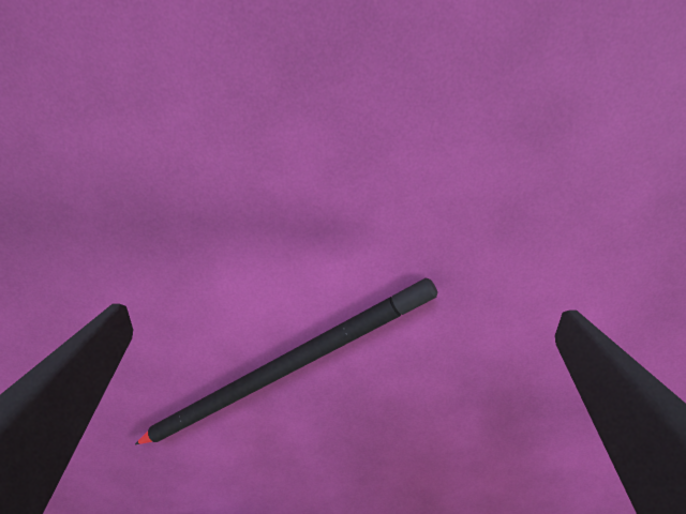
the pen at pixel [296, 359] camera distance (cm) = 15.5
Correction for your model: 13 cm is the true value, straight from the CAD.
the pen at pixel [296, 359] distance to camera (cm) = 13
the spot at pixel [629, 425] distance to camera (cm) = 6.3
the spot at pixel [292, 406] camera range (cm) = 15
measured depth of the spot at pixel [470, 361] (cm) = 13.7
